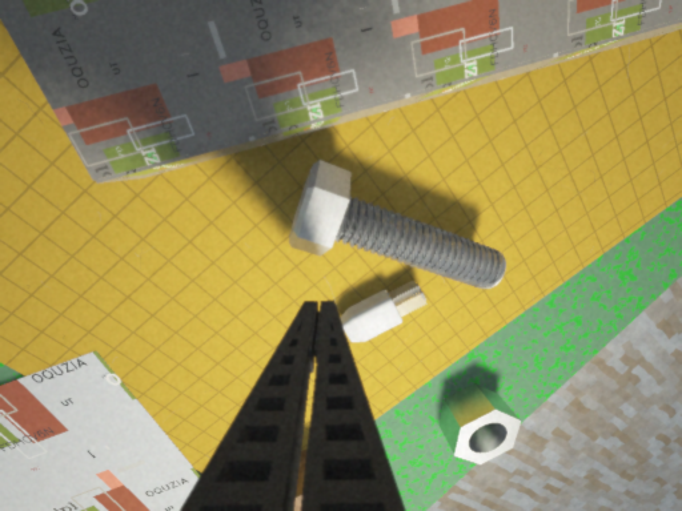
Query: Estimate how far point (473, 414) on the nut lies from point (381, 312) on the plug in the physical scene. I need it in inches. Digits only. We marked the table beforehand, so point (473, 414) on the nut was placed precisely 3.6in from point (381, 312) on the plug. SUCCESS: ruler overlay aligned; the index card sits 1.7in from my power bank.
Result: 3.6
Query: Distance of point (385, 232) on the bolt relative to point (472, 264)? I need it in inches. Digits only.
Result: 1.6
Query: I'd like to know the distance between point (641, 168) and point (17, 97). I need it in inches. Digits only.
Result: 10.7
